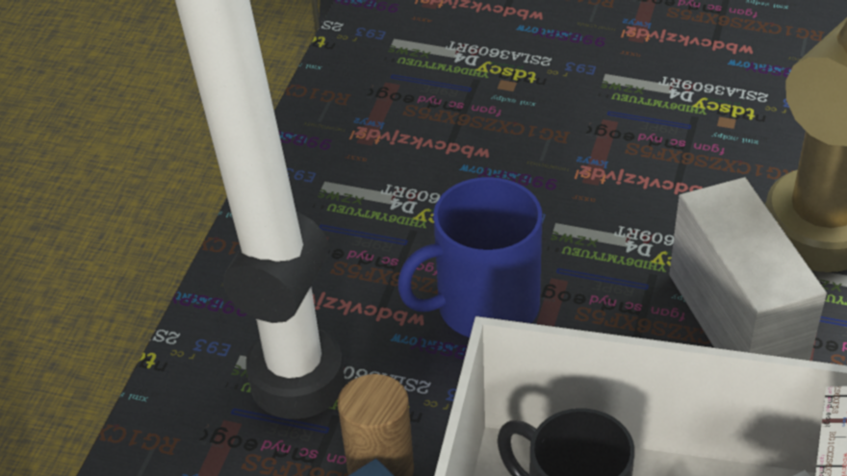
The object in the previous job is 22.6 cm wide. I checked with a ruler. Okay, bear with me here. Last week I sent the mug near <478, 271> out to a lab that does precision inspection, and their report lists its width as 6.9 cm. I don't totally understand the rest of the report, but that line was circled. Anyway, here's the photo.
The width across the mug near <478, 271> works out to 6.9 cm.
